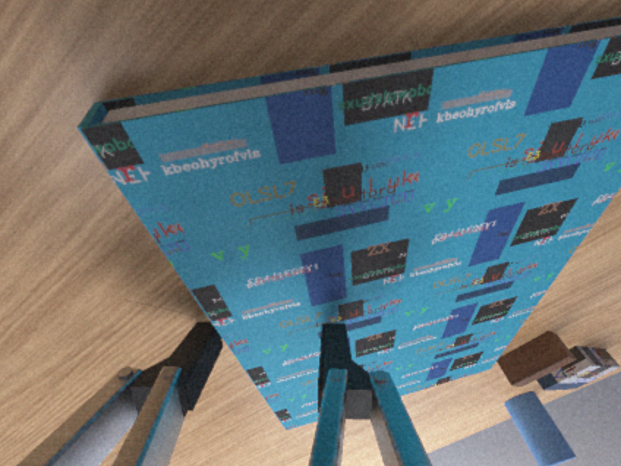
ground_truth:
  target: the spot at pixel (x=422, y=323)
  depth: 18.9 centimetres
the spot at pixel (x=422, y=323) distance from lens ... 18.9 centimetres.
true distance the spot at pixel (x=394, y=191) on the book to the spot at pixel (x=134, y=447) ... 11.6 centimetres.
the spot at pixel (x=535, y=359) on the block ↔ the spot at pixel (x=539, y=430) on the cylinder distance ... 23.3 centimetres.
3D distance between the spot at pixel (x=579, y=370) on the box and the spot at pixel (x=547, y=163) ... 36 centimetres.
